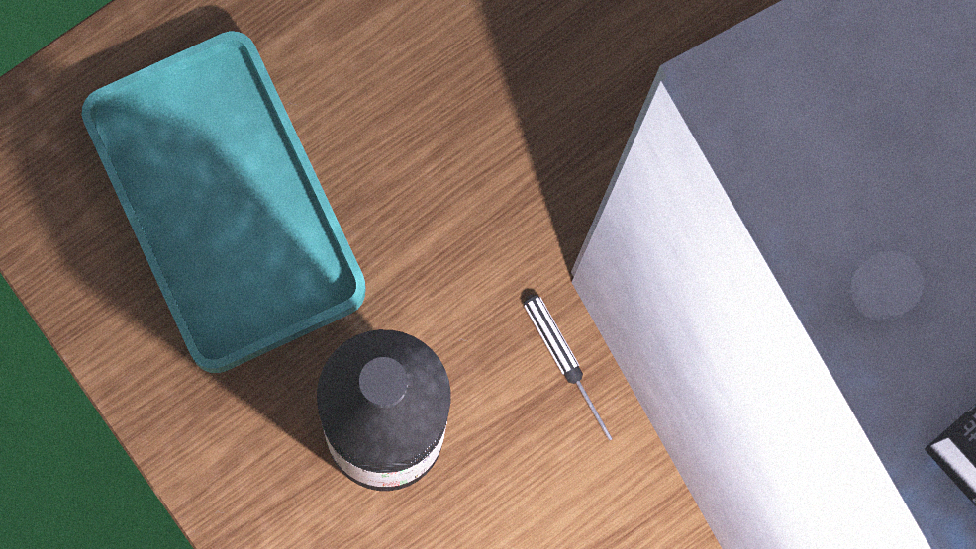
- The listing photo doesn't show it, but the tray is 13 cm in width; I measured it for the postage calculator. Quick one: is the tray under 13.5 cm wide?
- yep
